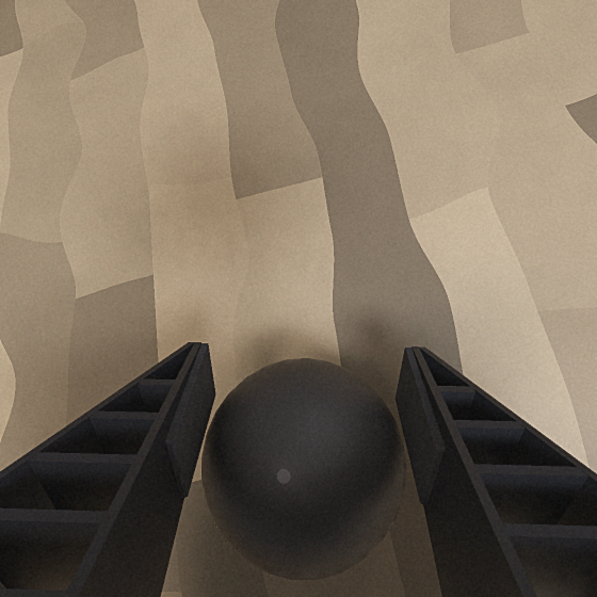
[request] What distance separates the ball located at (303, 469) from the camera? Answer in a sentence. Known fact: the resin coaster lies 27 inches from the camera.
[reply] I'd say 2.9 inches.
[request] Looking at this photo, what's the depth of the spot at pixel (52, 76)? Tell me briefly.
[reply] Close to 7.1 inches.
